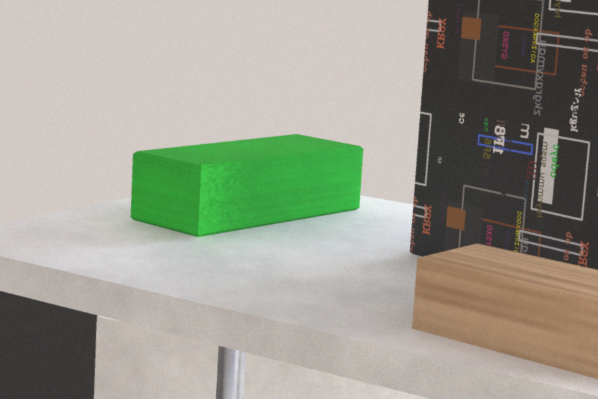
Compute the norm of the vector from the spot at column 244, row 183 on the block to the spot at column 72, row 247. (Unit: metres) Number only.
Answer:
0.087
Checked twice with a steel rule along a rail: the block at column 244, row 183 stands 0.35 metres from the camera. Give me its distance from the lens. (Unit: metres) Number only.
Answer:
0.35
